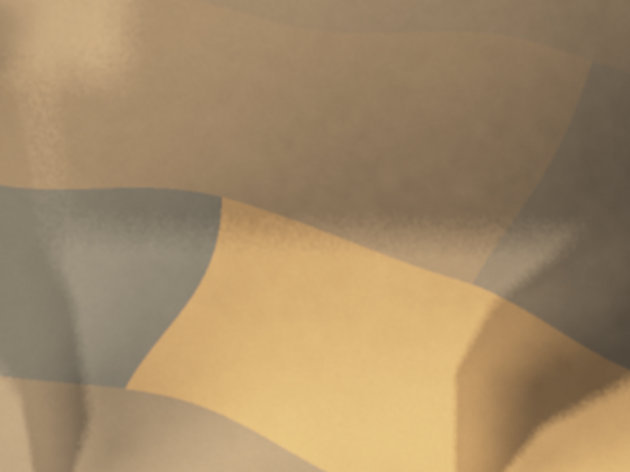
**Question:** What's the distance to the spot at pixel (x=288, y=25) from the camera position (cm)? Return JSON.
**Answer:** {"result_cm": 13.6}

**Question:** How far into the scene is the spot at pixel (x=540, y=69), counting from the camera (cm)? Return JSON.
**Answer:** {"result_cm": 13.2}

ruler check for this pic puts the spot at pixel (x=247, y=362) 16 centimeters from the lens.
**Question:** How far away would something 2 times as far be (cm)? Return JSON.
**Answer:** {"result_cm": 32}

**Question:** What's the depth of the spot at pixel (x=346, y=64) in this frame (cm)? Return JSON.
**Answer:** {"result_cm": 13.7}

